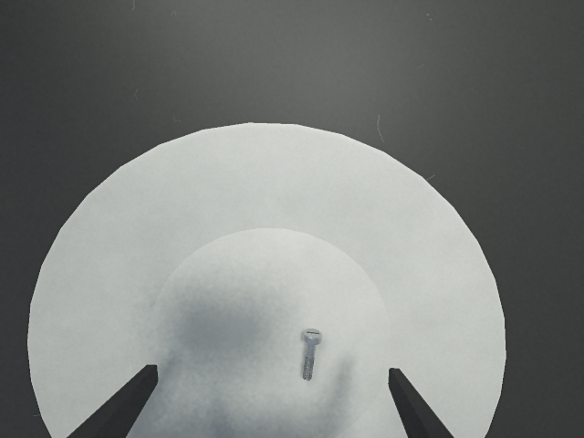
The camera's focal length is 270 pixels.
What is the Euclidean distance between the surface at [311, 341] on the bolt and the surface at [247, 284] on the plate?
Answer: About 50 millimeters.
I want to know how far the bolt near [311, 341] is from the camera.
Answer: Roughly 160 millimeters from the viewpoint.
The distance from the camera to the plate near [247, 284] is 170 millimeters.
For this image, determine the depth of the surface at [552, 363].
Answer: The camera is 182 millimeters from the surface at [552, 363].
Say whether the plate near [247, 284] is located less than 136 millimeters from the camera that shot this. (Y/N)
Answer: N
